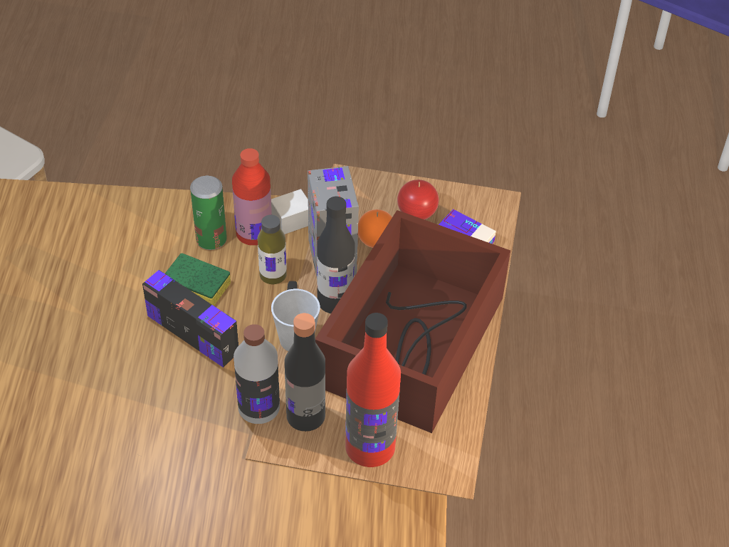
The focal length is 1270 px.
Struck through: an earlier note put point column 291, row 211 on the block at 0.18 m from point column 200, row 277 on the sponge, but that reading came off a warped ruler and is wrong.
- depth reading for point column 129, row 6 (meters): 3.96
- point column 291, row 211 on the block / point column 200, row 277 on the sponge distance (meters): 0.2
